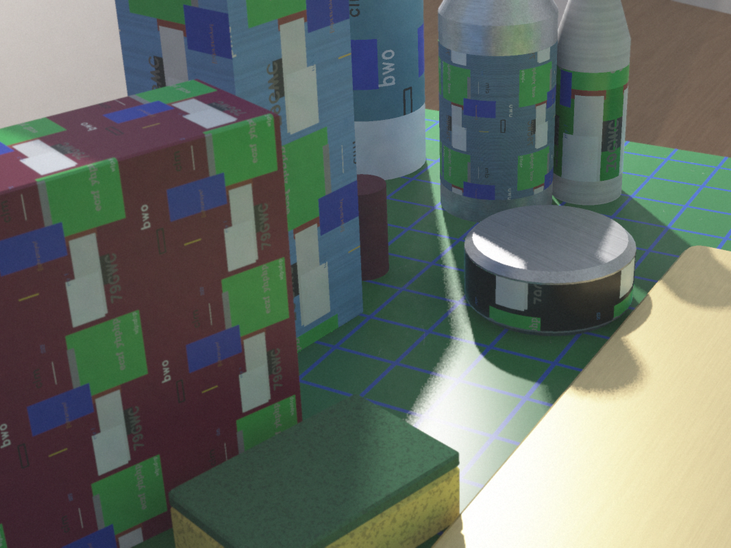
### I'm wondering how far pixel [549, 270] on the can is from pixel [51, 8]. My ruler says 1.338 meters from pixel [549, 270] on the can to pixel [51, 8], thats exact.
1.338 meters.

